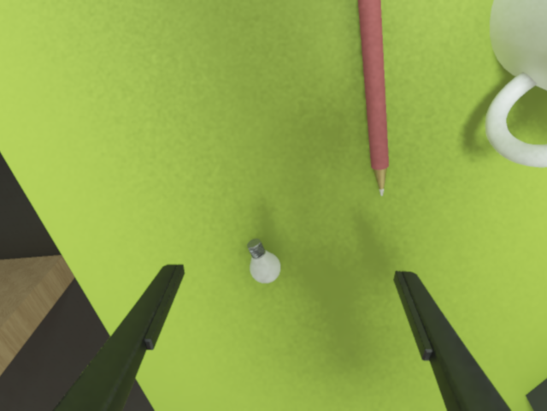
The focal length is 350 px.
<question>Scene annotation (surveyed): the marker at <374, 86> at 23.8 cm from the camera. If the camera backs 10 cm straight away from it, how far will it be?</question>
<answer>33.8 cm.</answer>
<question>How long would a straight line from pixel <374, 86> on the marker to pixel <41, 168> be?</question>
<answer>Around 28 cm.</answer>
